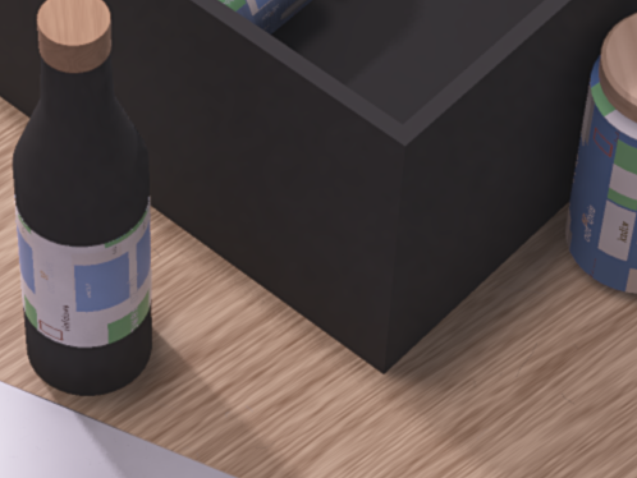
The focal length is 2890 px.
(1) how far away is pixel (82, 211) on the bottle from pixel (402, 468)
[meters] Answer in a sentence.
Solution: From pixel (82, 211) on the bottle to pixel (402, 468) it is 0.21 meters.
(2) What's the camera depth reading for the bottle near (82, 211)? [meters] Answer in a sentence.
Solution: Measured from the camera, the bottle near (82, 211) is 1.25 meters away.
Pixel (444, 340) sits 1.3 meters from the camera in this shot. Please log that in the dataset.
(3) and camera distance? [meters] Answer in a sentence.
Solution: The camera is separated from pixel (444, 340) by 1.3 meters.
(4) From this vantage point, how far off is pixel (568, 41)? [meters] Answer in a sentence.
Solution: The camera is separated from pixel (568, 41) by 1.24 meters.
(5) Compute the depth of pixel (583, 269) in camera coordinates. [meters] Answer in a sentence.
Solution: In camera coordinates, pixel (583, 269) has a depth of 1.32 meters.
